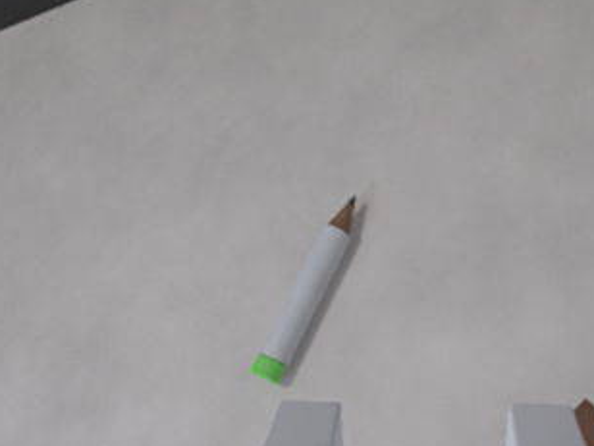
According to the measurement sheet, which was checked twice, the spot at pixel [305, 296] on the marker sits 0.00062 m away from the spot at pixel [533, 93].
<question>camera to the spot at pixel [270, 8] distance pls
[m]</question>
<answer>Roughly 0.504 m.</answer>
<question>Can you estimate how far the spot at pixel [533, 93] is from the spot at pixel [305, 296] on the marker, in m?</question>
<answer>I think there's been a mix-up: it looks like 0.151 m, not 0.00062 m.</answer>
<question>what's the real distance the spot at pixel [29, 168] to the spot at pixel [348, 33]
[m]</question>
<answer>Roughly 0.227 m.</answer>
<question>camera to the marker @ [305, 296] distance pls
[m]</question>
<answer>Roughly 0.377 m.</answer>
